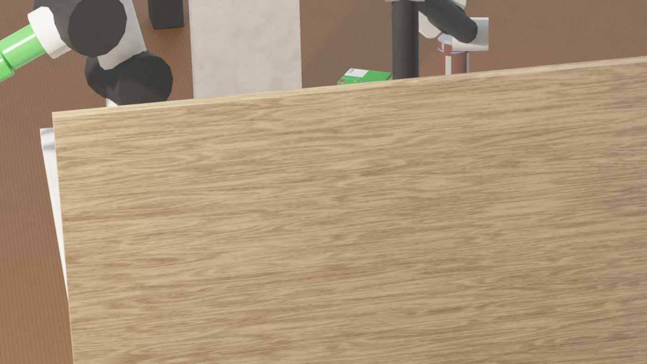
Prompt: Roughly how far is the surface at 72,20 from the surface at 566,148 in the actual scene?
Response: 2.7 feet

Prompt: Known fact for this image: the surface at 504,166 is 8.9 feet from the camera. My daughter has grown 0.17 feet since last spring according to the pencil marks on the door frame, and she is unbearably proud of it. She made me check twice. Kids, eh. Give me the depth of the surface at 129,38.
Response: 10.9 feet

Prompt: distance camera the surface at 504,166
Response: 8.9 feet

